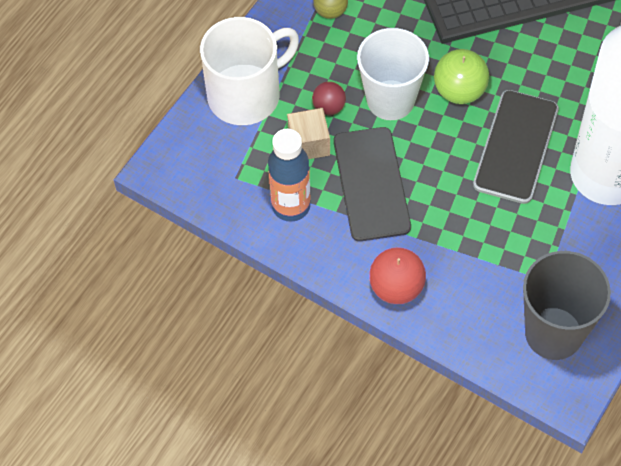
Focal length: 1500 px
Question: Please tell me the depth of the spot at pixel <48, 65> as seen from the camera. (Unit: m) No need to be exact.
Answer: approx. 2.8 m

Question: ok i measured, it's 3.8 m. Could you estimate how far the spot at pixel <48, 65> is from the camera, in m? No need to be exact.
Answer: 3.8 m

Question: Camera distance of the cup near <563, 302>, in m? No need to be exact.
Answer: approx. 2.2 m

